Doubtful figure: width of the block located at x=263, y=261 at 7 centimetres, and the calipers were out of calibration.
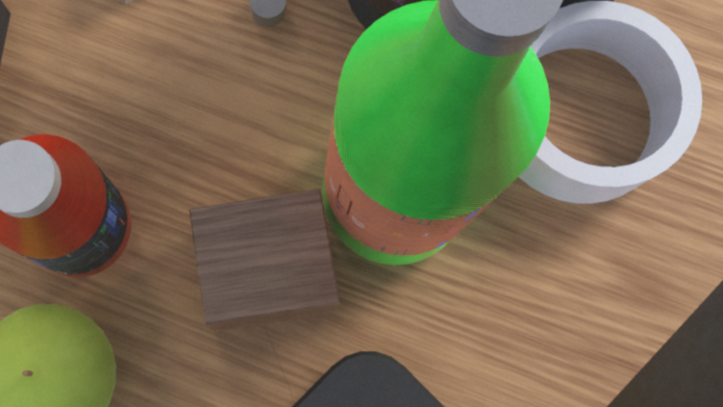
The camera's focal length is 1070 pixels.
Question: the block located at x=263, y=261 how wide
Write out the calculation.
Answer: Distance ≈ 49.4 cm
Edges: (198, 271), (329, 250)
Span in pixels = √((329 − 198)² + (271 − 250)²) = 133 px
True span = distance × span in pixels ÷ focal length = 49.4 × 133 ÷ 1070 = 6.1 cm
